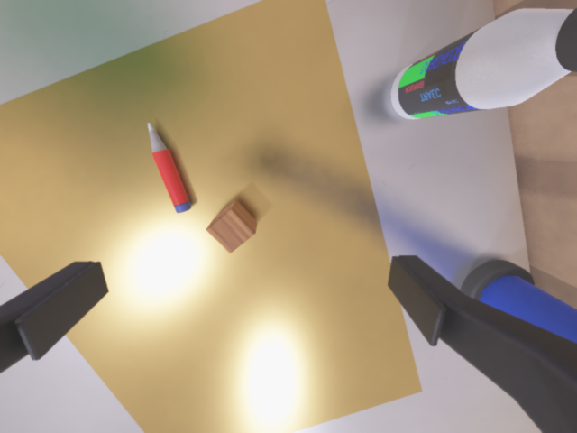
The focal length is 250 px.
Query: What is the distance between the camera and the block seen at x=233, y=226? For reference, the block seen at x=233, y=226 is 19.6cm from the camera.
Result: 19.6cm
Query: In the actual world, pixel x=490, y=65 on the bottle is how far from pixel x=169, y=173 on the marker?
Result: 20.8cm
